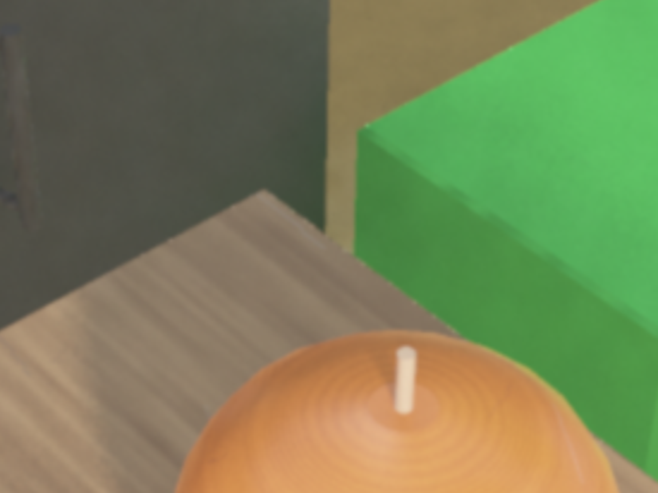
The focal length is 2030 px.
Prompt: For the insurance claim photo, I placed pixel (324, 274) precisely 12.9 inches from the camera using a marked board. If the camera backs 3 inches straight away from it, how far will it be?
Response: 15.9 inches

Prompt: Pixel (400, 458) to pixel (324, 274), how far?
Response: About 4.1 inches

